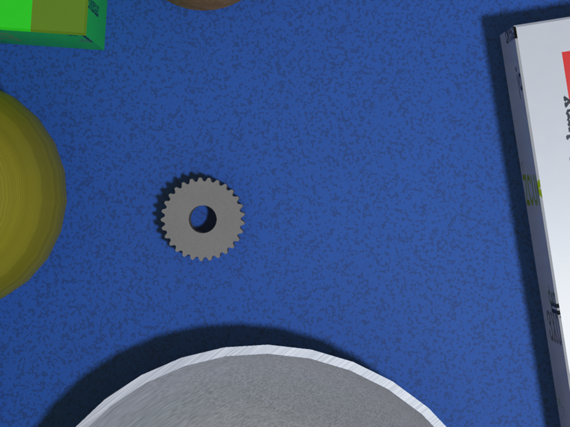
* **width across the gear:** 2.8 centimetres
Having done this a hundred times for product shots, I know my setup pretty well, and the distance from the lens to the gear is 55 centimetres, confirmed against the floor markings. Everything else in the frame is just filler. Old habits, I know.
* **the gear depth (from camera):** 55 centimetres
